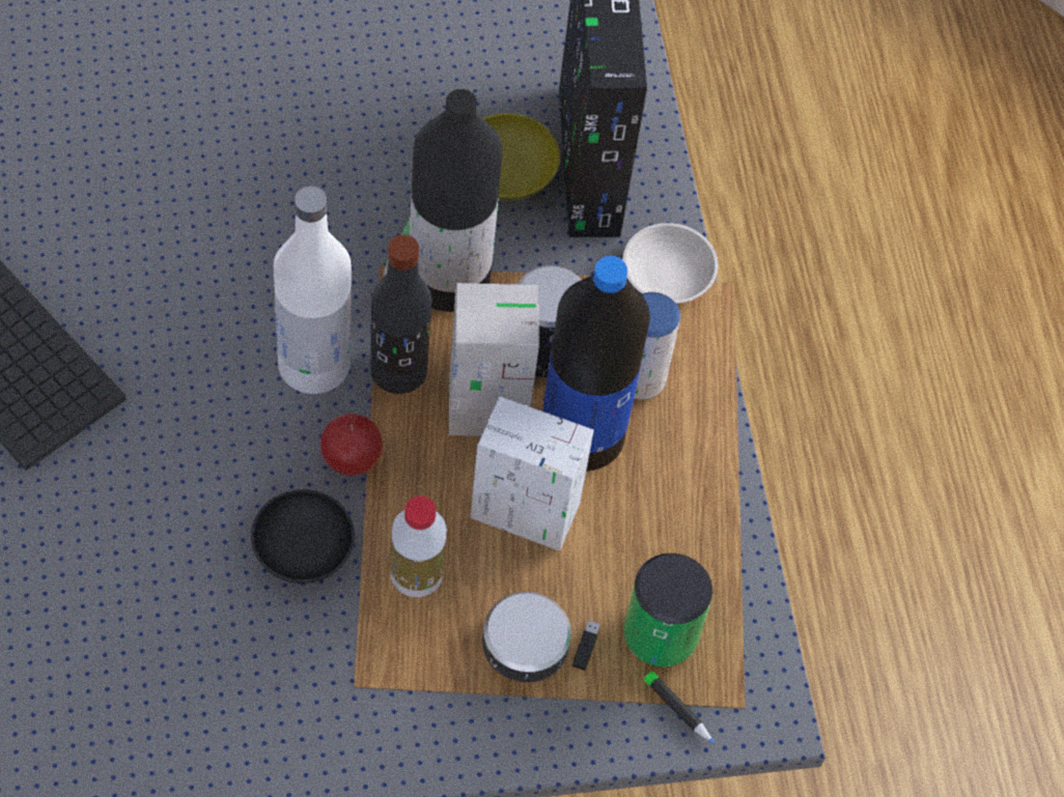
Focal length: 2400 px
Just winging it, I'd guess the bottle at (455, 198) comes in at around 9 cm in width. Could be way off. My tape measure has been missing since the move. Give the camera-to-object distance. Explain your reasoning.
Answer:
Actual size ≈ 8.5 cm
Opposite edges: (412, 196), (496, 204)
Apparent size = √((496 − 412)² + (204 − 196)²) = 84 px
Depth = focal length × actual size / apparent size = 2400 × 8.5 / 84 = 242.9 cm
